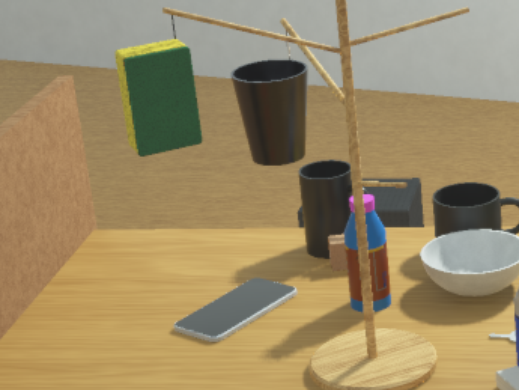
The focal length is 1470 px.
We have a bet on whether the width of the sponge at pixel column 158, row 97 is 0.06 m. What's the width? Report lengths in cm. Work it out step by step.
Depth ≈ 143.1 cm
Edge pixels: (122, 103), (195, 92)
Apparent size = √((195 - 122)² + (103 - 92)²) = 74 px
True size = depth × apparent size / focal length = 143.1 × 74 / 1470 = 7.2 cm
